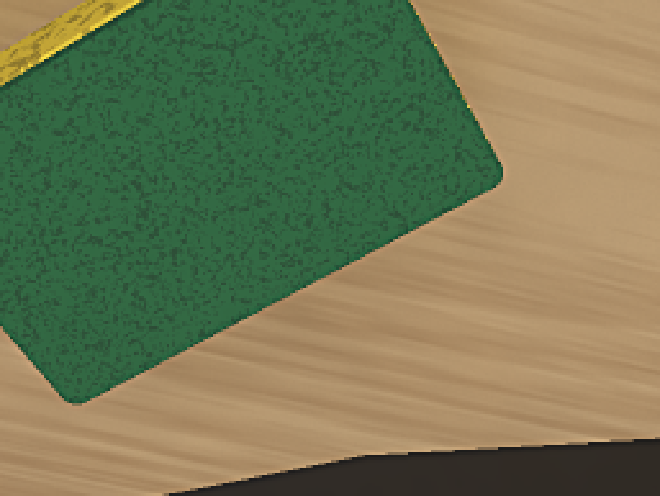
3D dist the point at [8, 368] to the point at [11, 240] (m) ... 0.061
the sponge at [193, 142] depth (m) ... 0.204
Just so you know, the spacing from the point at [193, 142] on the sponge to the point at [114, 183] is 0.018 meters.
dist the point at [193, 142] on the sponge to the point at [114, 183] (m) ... 0.018
